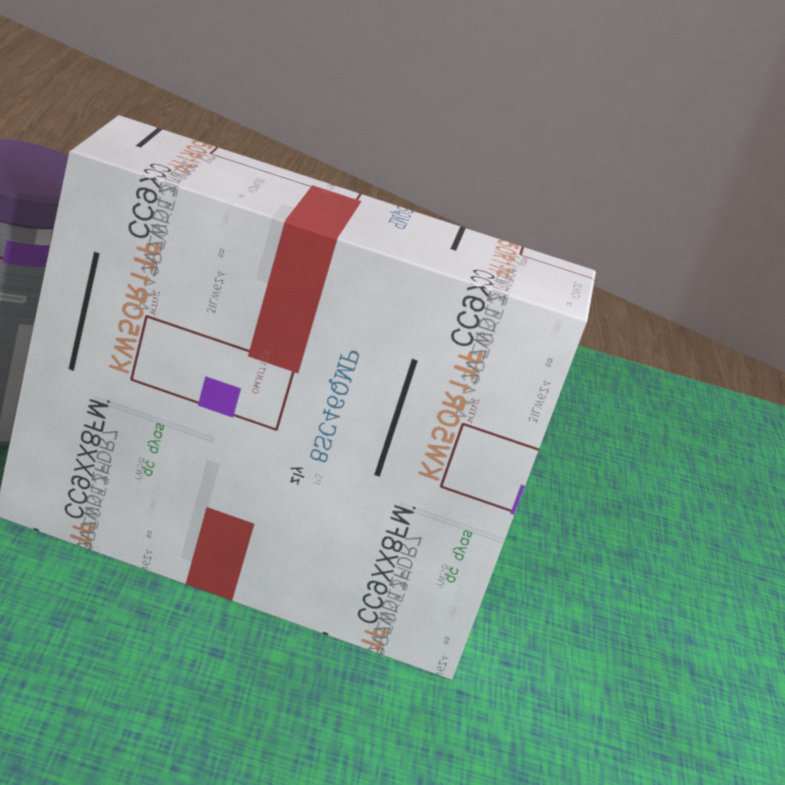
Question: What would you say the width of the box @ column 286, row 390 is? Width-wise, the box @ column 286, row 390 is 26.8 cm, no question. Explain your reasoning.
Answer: Physical size ≈ 26.8 cm (your figure)
There's nothing to calculate: the width is 26.8 cm.
